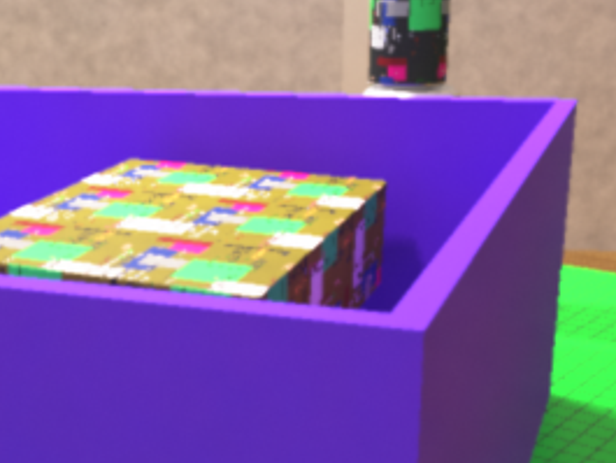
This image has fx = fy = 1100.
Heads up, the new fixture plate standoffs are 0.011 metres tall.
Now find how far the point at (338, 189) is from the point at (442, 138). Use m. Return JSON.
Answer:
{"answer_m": 0.071}
